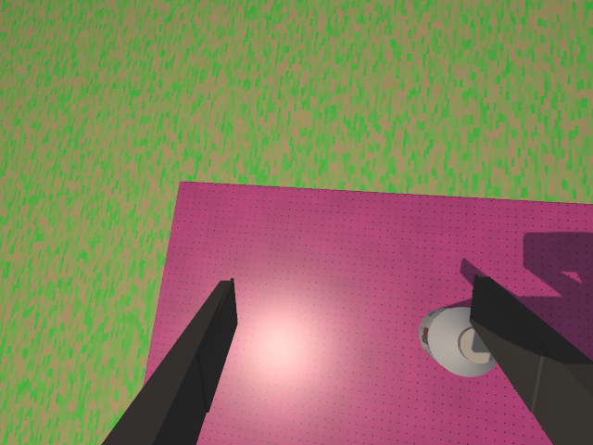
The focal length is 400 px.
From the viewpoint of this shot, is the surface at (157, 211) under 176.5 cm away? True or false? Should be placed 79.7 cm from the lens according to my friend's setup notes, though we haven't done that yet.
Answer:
true
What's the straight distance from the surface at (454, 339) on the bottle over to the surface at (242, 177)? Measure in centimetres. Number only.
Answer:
112.7
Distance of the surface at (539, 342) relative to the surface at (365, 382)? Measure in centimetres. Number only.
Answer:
48.5
